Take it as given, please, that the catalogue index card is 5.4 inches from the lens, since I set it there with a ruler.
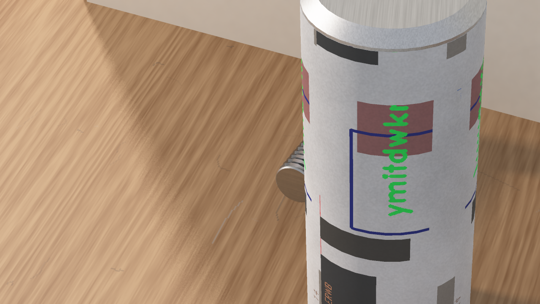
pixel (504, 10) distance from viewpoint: 24 inches
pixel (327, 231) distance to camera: 19.6 inches
